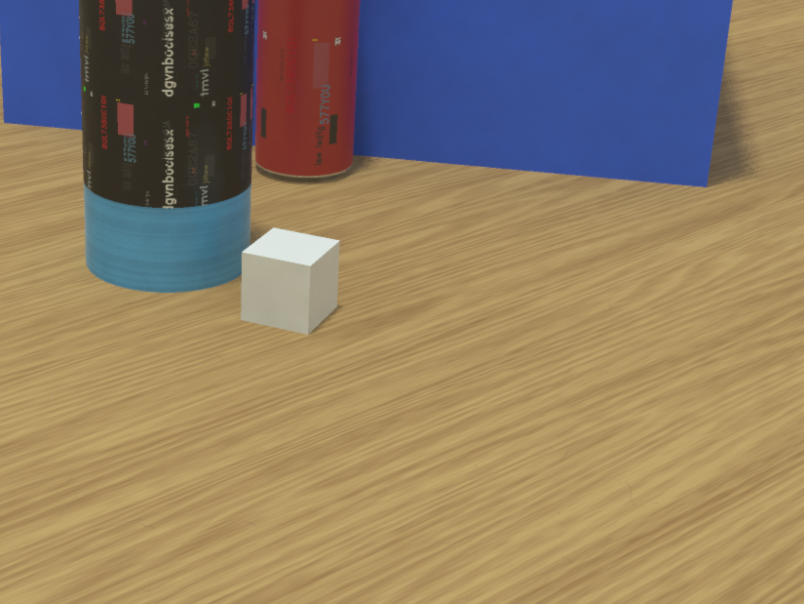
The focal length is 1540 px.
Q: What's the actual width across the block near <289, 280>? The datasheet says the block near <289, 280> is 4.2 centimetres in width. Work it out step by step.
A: Real size ≈ 4.2 cm (your figure)
Answer: 4.2 cm
